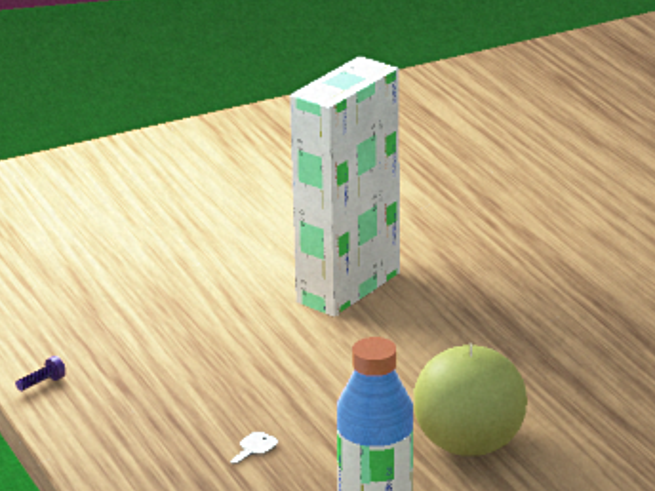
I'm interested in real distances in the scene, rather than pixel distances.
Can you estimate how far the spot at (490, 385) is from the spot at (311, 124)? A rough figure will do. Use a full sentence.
The segment joining the spot at (311, 124) and the spot at (490, 385) has a length of 28 cm.
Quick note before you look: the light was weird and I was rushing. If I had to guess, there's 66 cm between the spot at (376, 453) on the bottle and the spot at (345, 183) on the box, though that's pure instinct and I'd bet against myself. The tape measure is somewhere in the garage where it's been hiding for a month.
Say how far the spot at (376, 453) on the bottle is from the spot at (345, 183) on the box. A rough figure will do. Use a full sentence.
The vector from the spot at (376, 453) on the bottle to the spot at (345, 183) on the box has a length of 34 cm.
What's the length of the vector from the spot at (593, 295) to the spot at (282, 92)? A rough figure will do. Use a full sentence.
From the spot at (593, 295) to the spot at (282, 92) it is 217 cm.
